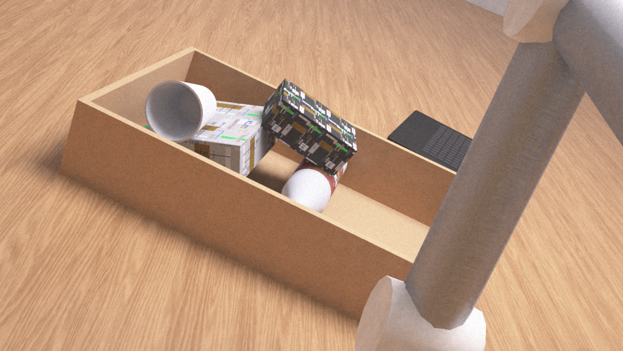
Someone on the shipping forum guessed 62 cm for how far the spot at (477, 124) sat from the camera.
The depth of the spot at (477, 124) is 204.7 cm.
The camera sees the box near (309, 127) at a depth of 110.2 cm.
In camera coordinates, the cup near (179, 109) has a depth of 108.3 cm.
